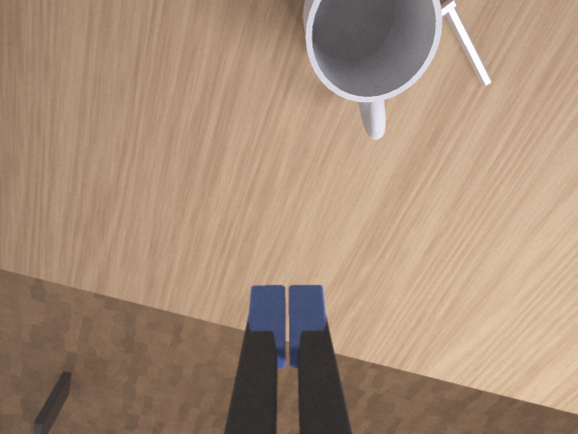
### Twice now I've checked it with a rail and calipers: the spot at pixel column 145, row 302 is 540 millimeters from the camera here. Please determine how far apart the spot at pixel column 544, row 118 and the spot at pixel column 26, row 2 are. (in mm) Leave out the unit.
493

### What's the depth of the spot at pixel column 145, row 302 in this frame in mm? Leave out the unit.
540

